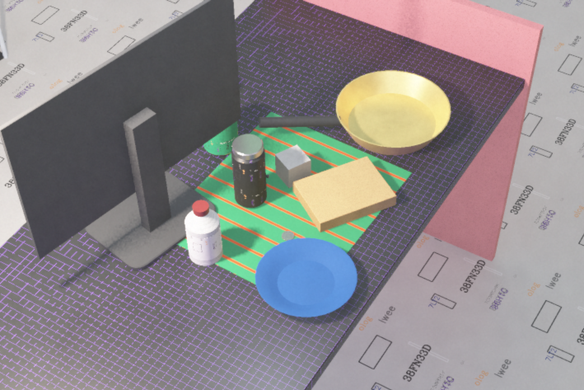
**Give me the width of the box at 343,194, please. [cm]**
roughly 17 cm

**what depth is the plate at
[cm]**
roughly 195 cm

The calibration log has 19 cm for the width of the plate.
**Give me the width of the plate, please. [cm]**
19 cm

